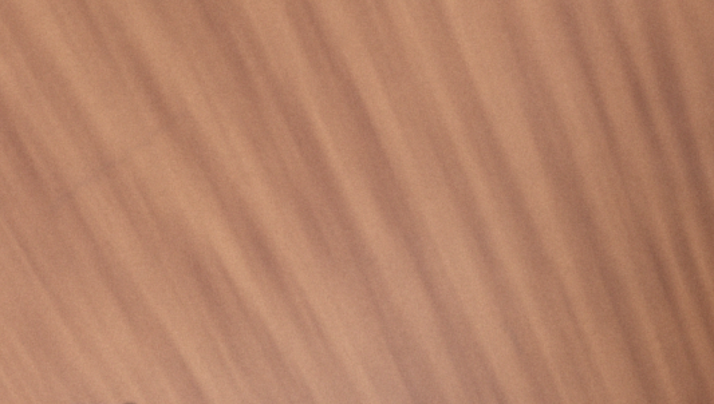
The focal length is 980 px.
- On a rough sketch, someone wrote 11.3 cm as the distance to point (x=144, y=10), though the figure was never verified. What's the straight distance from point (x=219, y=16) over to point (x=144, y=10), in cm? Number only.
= 0.8
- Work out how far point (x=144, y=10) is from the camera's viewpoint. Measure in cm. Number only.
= 10.3
